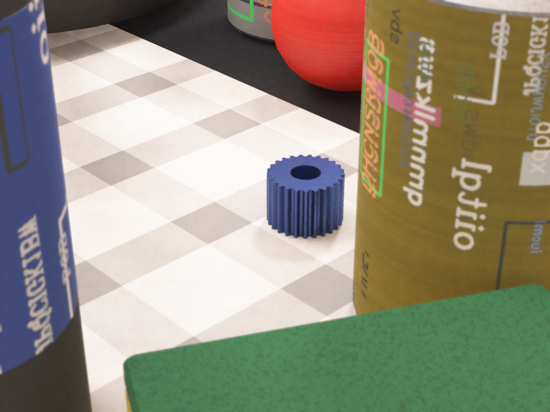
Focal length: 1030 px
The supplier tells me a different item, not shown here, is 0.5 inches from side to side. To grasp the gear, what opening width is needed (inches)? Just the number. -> 1
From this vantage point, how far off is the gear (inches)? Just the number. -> 13
